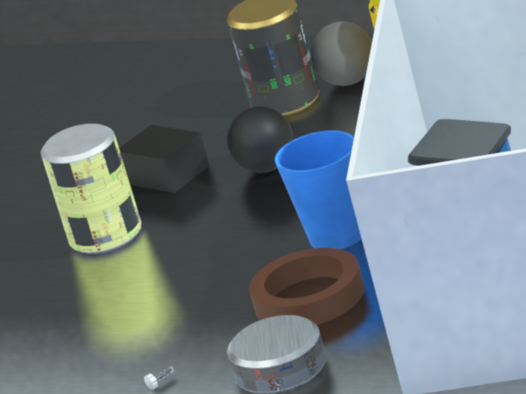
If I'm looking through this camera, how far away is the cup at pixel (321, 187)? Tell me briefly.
Approximately 3.17 m.
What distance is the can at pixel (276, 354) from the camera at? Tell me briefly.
Maybe 2.99 m.
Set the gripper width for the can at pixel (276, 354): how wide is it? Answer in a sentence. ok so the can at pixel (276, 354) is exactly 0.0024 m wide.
0.0024 m can't be right. It looks like about 0.08 m.
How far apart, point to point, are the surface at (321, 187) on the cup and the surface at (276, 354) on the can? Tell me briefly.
Around 0.24 m, point to point.
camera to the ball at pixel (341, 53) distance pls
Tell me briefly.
Estimated at 3.48 m.
